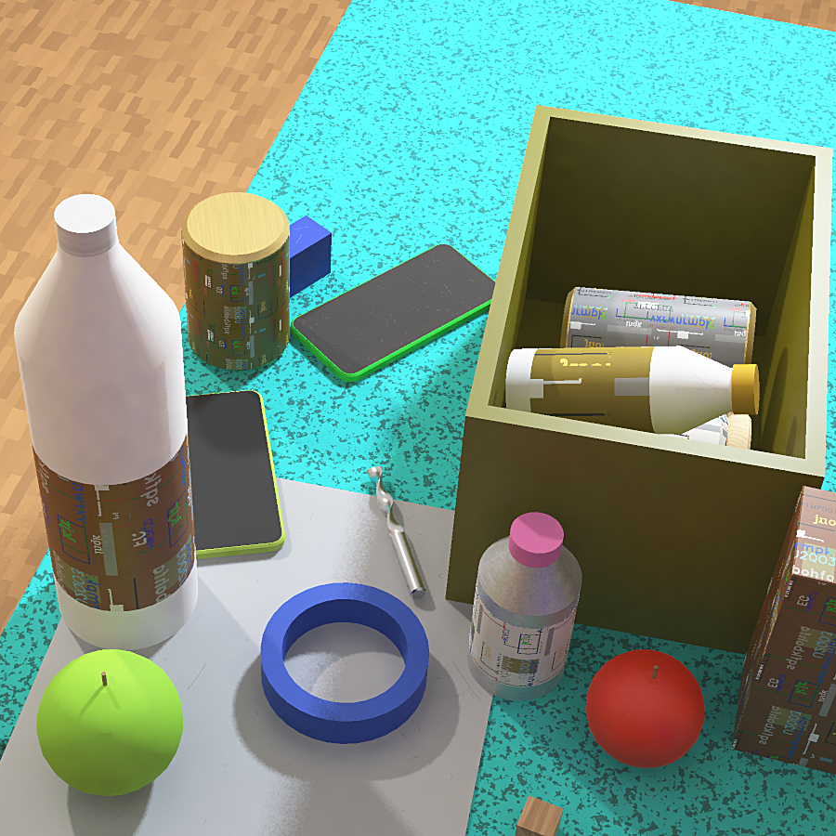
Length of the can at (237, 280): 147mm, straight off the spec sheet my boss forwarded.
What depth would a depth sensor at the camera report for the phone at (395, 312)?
It's 1457mm away.
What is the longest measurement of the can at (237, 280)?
From what you told me, 147mm.
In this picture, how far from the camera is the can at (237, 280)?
1337mm from the camera.
